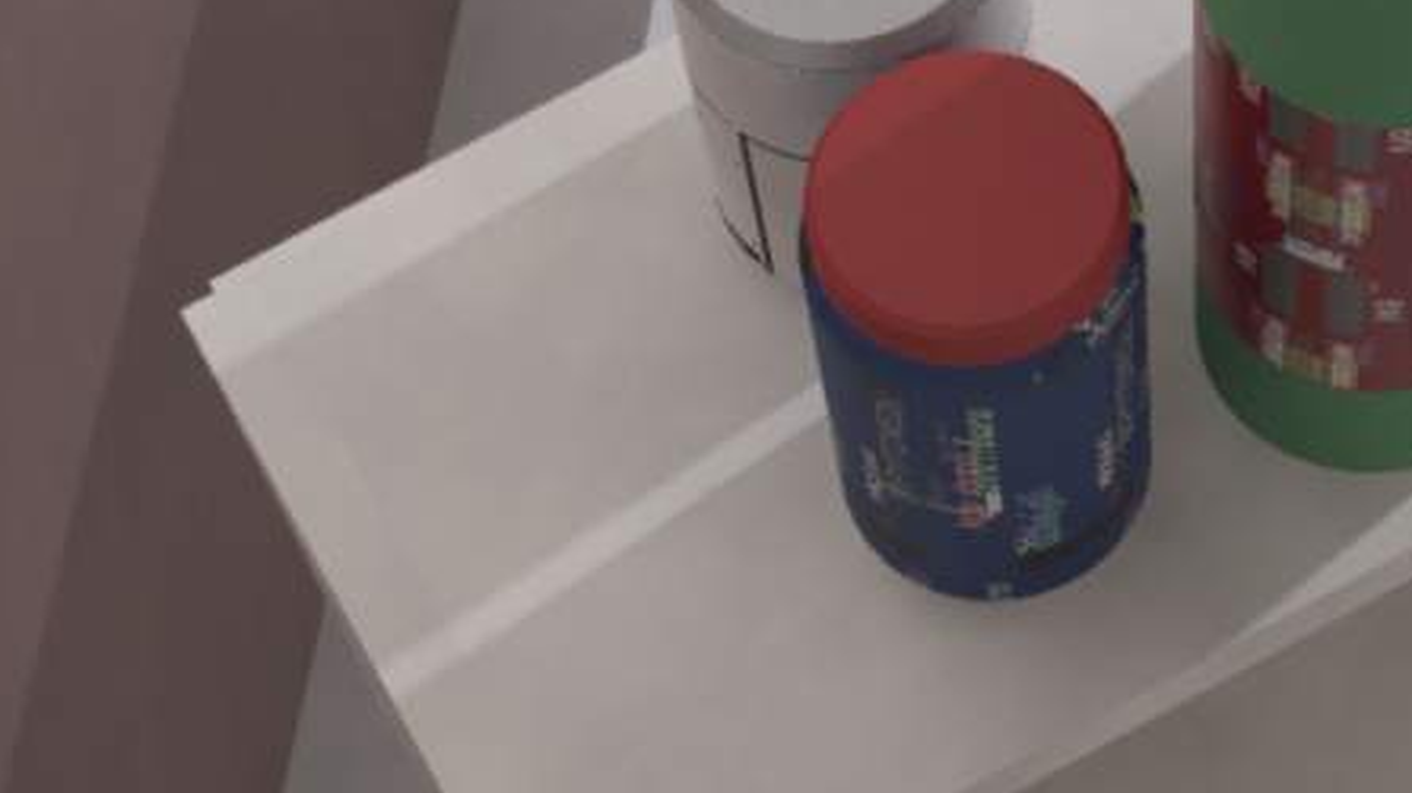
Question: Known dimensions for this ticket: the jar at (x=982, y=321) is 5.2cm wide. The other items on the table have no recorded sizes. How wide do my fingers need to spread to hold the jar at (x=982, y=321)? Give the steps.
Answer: Physical size ~ 5.2 cm (your figure)
No estimate is needed, so the answer is 5.2 cm.
